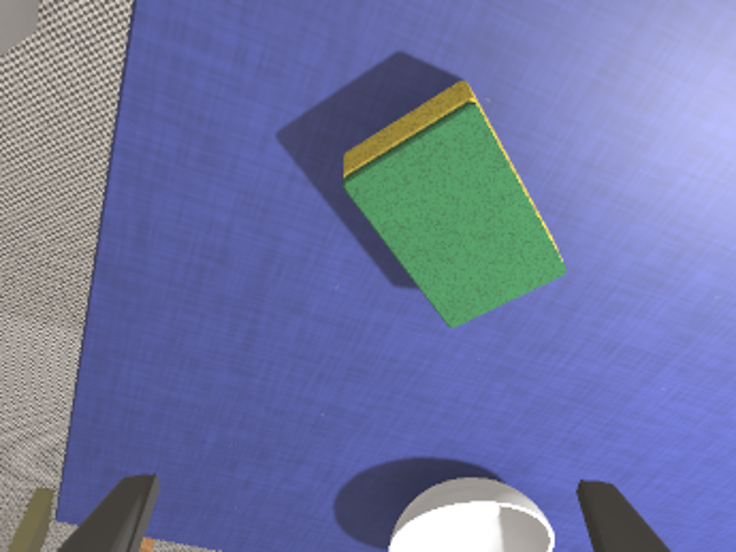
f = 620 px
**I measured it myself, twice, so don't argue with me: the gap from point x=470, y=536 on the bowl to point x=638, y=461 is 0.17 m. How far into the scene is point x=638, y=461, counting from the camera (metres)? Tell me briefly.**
Point x=638, y=461 has a depth from the camera of 0.527 m.

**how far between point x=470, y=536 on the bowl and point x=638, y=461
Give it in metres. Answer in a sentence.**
The straight-line distance between point x=470, y=536 on the bowl and point x=638, y=461 is 0.17 m.

